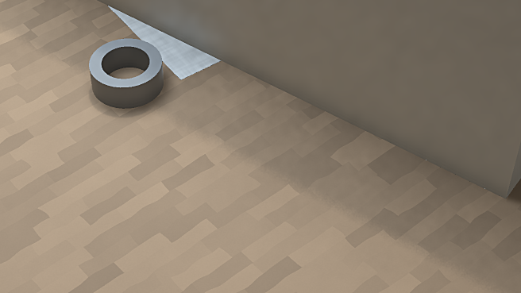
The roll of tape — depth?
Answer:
680 mm
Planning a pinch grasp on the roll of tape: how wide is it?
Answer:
46 mm
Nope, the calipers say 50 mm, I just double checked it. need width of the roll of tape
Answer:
50 mm
